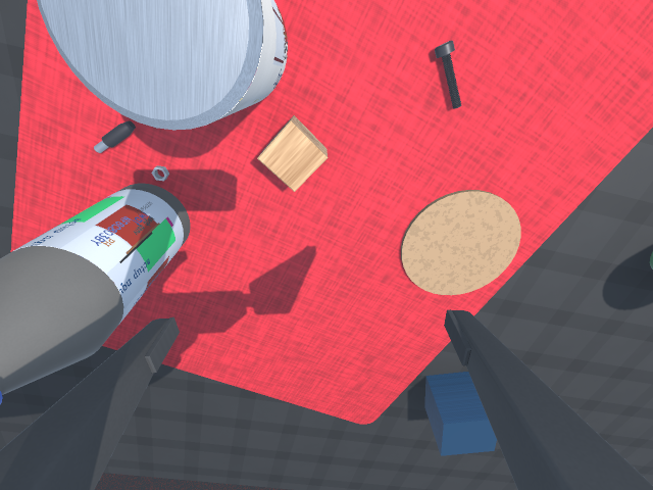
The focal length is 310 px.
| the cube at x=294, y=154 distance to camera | 20.1 cm |
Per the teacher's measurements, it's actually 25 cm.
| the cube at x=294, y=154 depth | 25 cm |
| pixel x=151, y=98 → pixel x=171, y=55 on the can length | 2.1 cm |
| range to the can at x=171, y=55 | 13.4 cm |
